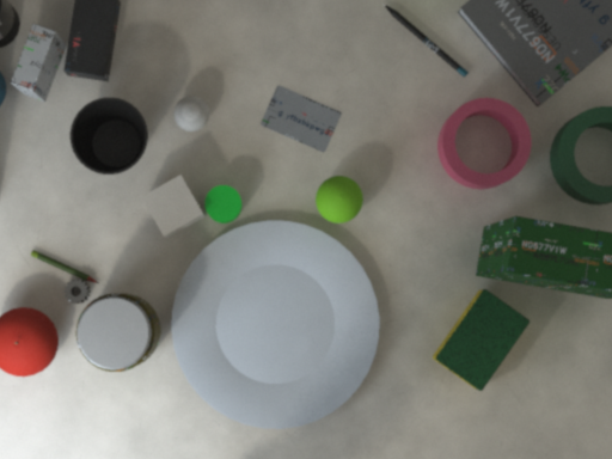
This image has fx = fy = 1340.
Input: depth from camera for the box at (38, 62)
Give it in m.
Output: 1.54 m
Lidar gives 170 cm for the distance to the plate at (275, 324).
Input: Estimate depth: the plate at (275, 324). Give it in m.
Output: 1.7 m
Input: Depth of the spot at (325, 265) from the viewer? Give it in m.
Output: 1.7 m
